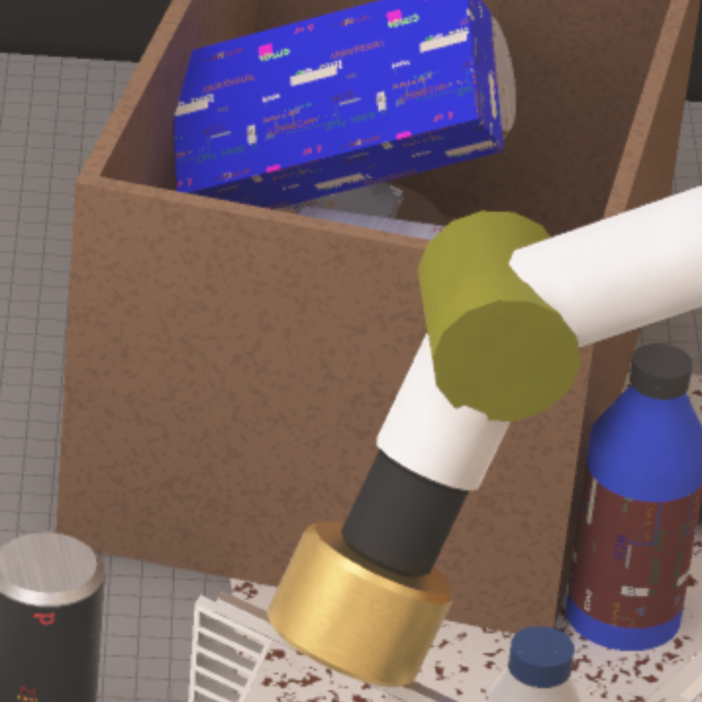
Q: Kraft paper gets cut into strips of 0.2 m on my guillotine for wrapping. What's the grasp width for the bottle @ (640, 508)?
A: about 0.06 m
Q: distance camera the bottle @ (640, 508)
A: about 1.99 m
